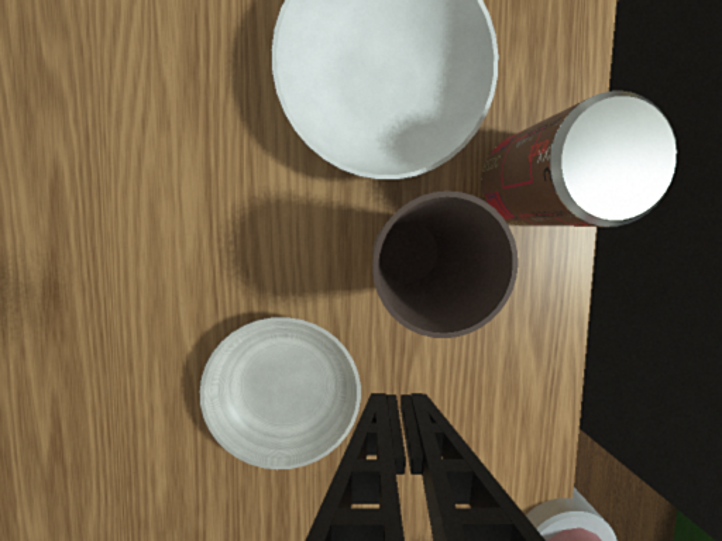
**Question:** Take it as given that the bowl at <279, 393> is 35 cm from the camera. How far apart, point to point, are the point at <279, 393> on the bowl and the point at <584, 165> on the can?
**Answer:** 29.2 cm

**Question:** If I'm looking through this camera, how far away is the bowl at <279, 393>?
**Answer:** 35 cm

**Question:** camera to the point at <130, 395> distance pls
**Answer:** 34.4 cm

